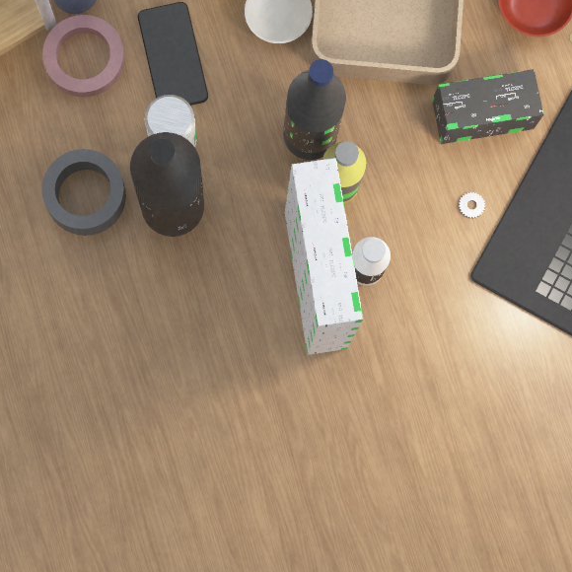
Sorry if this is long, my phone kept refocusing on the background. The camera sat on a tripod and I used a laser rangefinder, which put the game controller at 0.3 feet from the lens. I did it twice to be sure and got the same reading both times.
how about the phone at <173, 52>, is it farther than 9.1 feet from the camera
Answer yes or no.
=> No.
